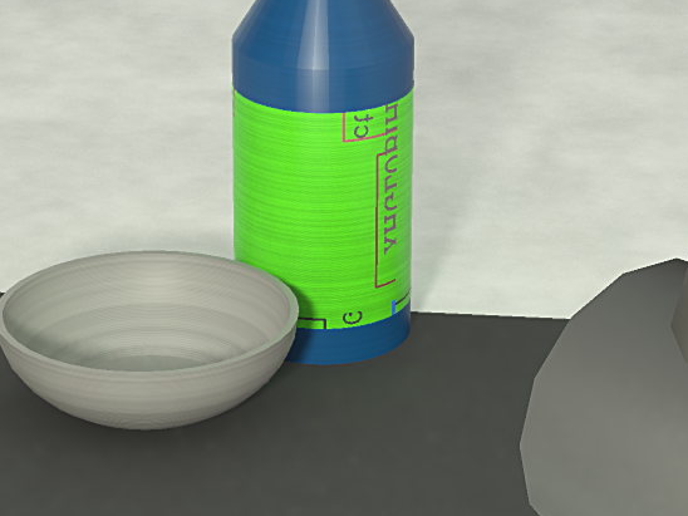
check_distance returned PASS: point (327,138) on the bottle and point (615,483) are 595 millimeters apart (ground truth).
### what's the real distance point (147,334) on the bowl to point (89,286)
Roughly 34 millimeters.

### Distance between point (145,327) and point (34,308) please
Roughly 54 millimeters.

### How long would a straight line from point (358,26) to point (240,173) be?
Roughly 90 millimeters.

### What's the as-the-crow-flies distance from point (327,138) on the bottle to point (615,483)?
595 millimeters.

